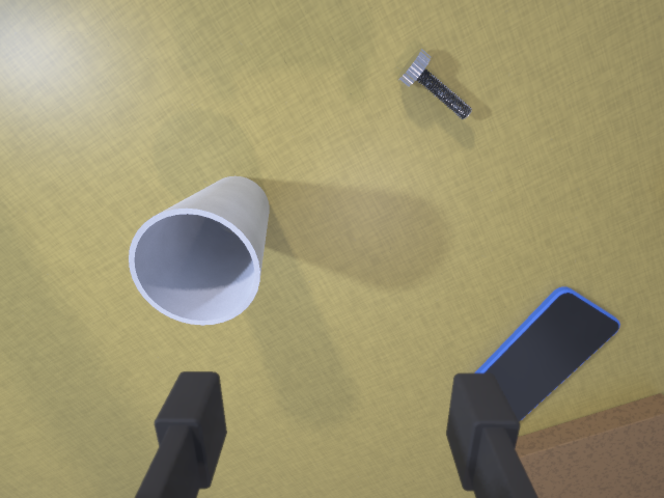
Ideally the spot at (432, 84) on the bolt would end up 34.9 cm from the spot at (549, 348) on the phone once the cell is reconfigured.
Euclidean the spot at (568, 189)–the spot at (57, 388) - 48.5 cm
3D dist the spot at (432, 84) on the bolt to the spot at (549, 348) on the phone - 25.2 cm
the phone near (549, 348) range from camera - 36.3 cm
